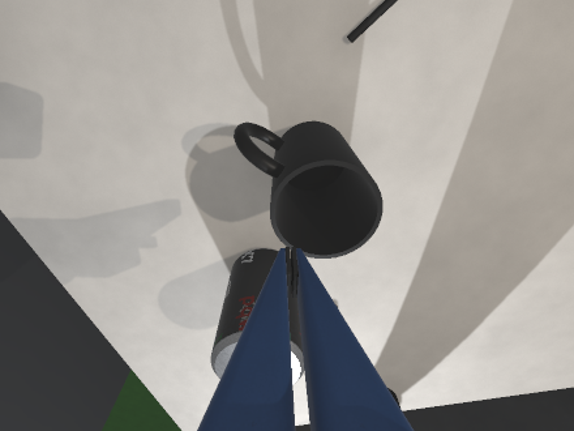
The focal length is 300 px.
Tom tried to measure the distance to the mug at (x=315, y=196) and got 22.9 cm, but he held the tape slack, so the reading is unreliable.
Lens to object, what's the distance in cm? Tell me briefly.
Looks like 26.5 cm.
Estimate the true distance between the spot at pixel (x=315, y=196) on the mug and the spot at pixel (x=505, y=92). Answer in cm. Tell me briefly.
17 cm or so.
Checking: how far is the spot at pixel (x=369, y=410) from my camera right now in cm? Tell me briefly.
Approximately 7.9 cm.
